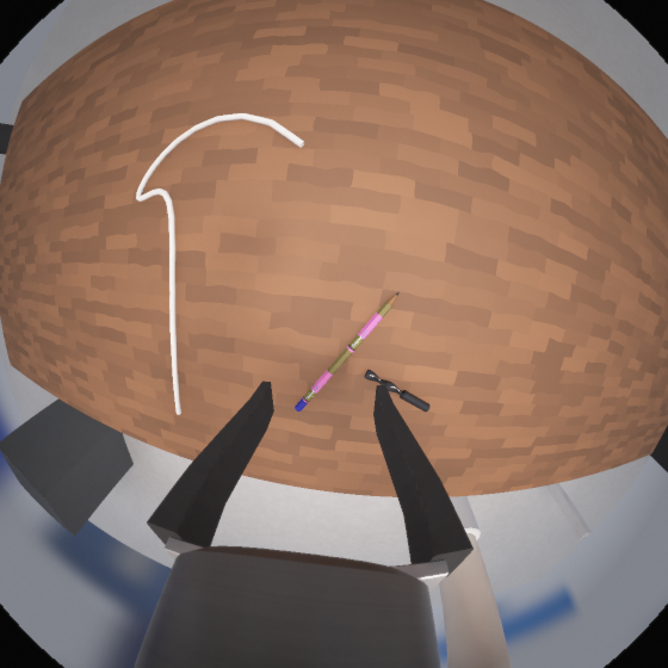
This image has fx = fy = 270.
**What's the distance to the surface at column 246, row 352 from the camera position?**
23.4 centimetres

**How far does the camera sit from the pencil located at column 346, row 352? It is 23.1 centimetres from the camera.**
23.1 centimetres

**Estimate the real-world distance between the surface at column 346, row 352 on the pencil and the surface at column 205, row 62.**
34.6 centimetres

